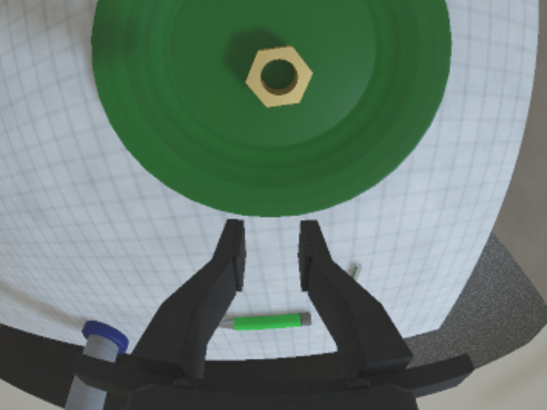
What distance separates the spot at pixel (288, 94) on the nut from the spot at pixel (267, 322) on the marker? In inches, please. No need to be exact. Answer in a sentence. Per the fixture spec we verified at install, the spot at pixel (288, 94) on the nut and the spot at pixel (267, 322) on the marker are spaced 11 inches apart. It's 11 inches, as stated.
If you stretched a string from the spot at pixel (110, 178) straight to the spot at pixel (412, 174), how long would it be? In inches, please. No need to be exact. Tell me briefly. Straight line: 11 inches.
